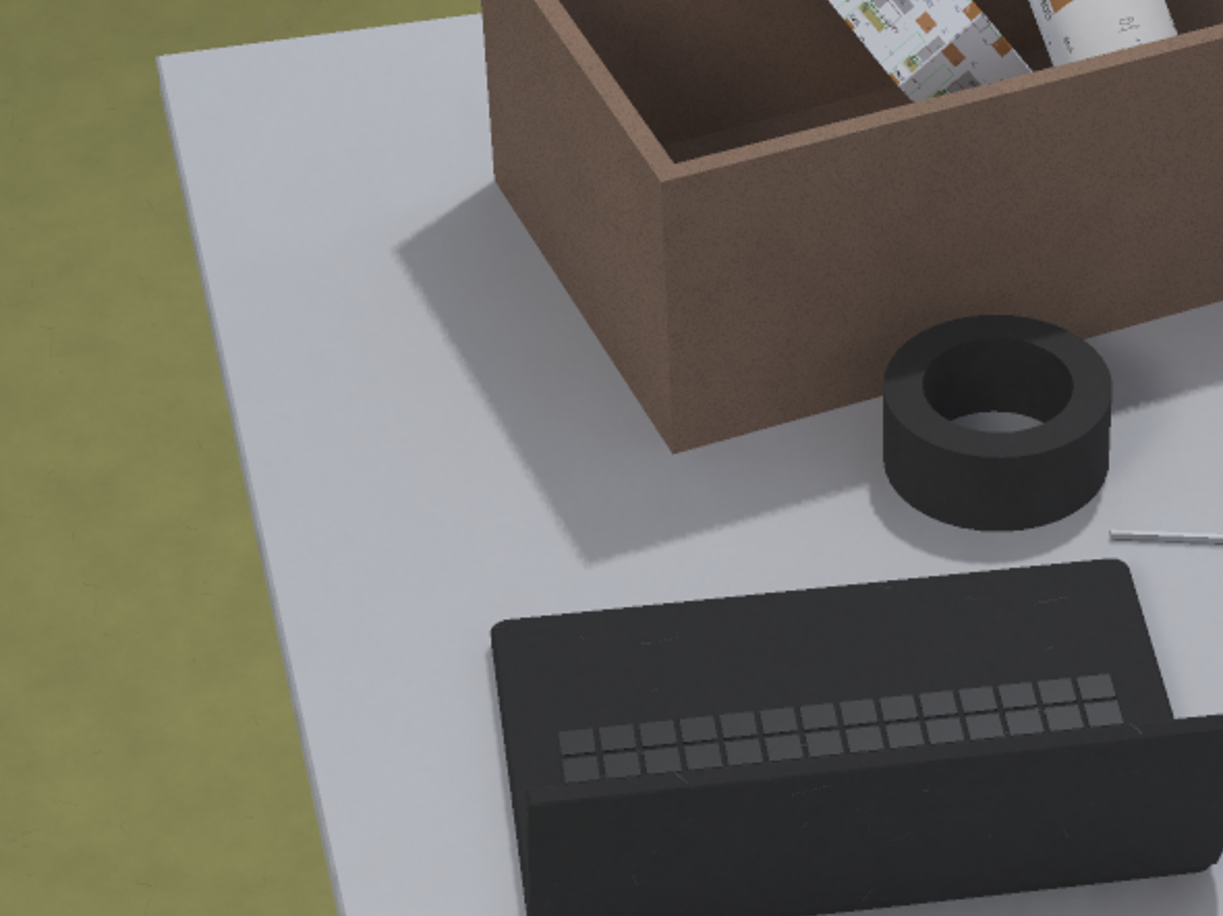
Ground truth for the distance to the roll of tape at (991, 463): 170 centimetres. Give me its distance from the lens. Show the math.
Distance ≈ 170.0 cm (from the question)
No estimate is needed, so the answer is 170.0 cm.
